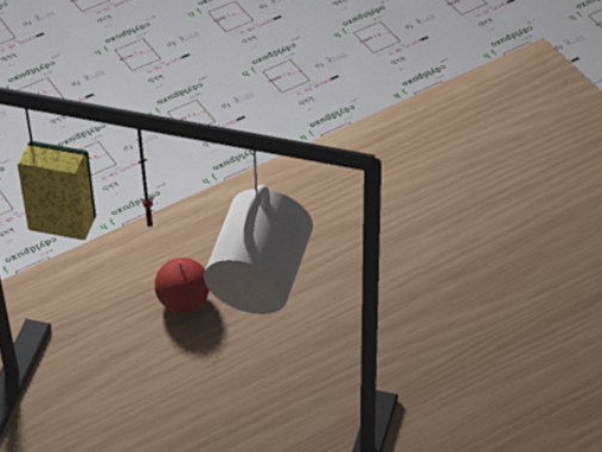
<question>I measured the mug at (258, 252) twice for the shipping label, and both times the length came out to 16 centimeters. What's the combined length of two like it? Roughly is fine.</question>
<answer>32 centimeters</answer>
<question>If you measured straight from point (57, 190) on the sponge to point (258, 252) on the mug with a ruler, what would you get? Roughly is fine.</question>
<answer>27 centimeters</answer>
